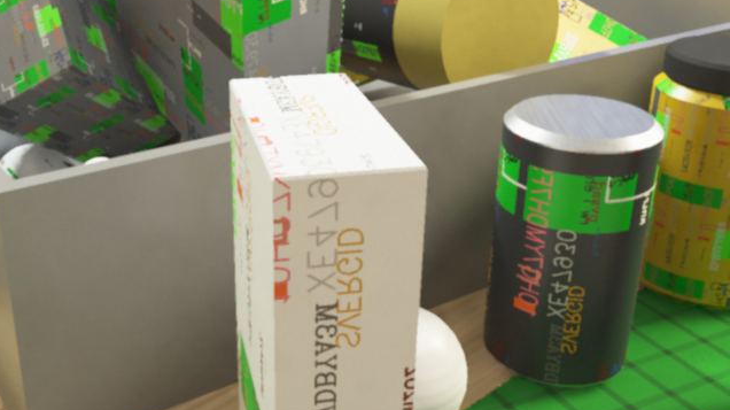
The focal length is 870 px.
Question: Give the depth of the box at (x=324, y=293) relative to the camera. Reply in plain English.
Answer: Close to 23 centimetres.

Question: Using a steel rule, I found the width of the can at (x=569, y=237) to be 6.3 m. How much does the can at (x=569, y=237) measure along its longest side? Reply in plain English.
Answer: Roughly 13.3 centimetres.

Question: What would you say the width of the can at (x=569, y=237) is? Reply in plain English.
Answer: 6.3 m can't be right. It looks like about 6.3 centimetres.

